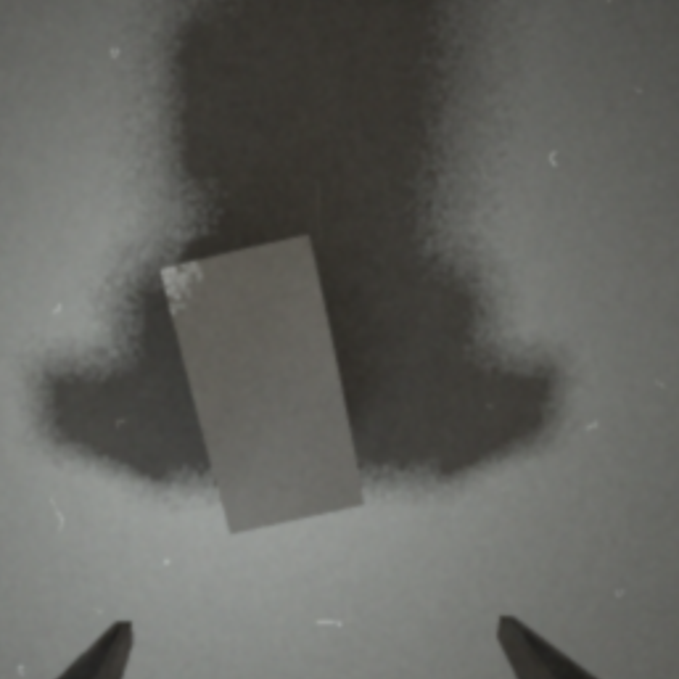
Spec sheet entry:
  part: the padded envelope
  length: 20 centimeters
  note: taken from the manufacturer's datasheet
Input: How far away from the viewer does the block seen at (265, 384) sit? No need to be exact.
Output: Estimated at 14 centimeters.
